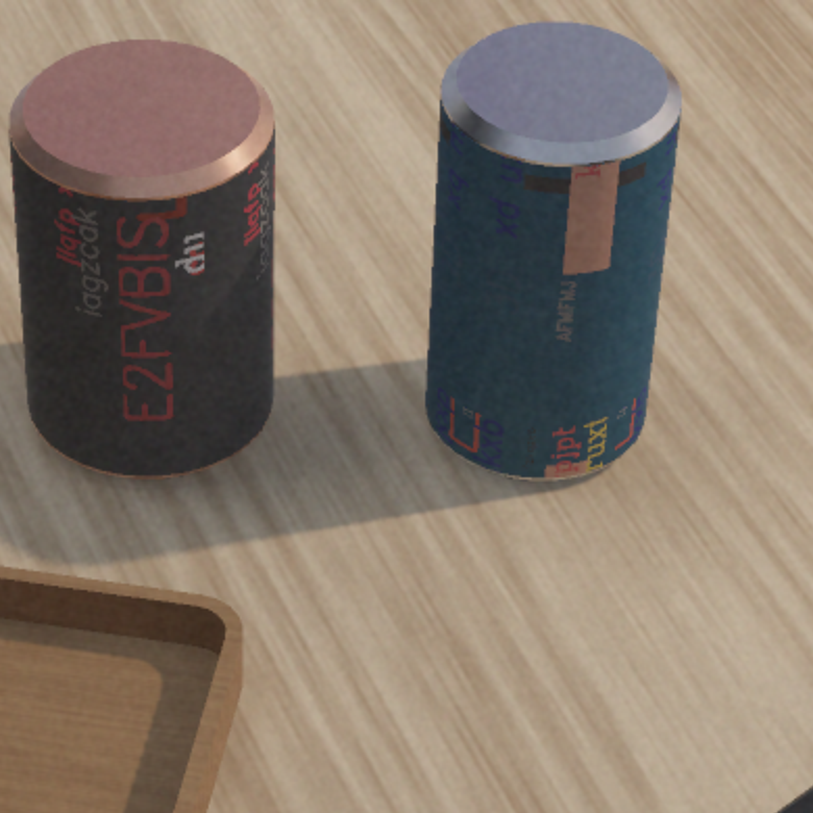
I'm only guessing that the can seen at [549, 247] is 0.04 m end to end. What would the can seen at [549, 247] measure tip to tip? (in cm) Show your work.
Distance ≈ 85.1 cm
Edge pixels: (540, 481), (565, 23)
Span in pixels = √((565 − 540)² + (481 − 23)²) = 459 px
Focal length ≈ 2980 px
Actual span = distance × span in pixels / focal length = 85.1 × 459 / 2980 = 13.1 cm
